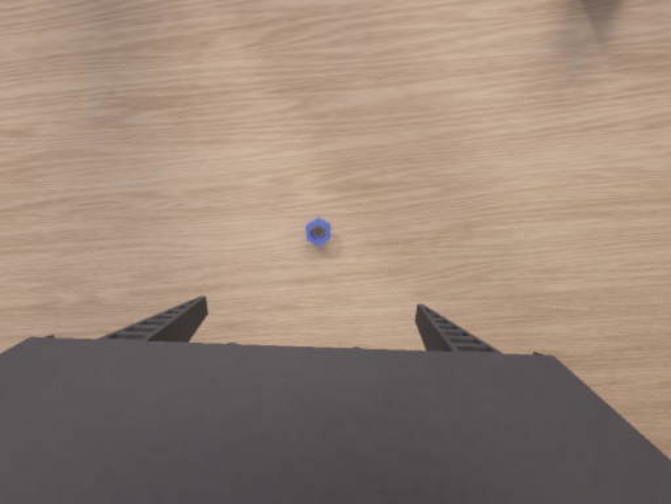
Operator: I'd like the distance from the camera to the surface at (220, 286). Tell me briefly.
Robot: Close to 250 mm.
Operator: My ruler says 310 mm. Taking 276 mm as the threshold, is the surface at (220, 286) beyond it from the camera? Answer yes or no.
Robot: yes
